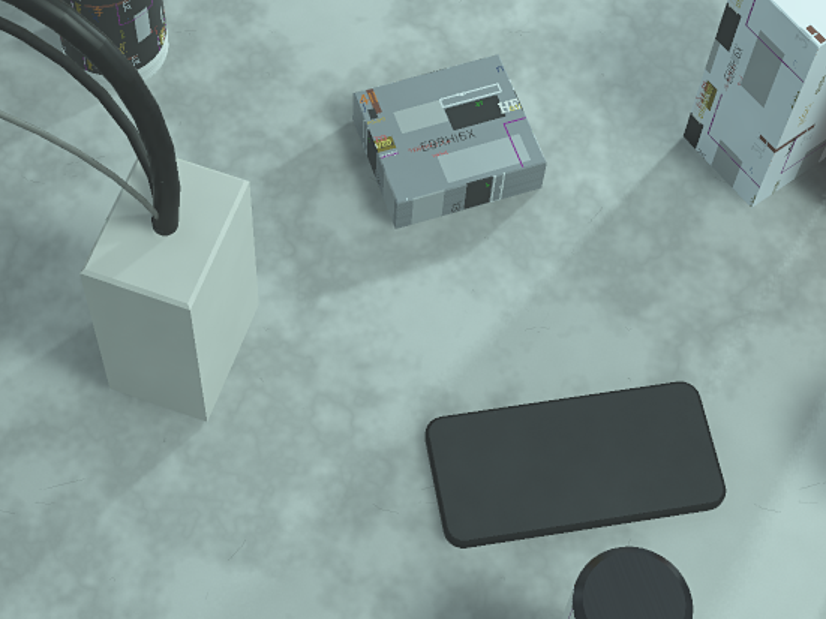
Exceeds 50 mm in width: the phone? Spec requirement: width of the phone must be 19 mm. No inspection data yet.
yes

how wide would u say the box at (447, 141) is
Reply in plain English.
Maybe 93 mm.

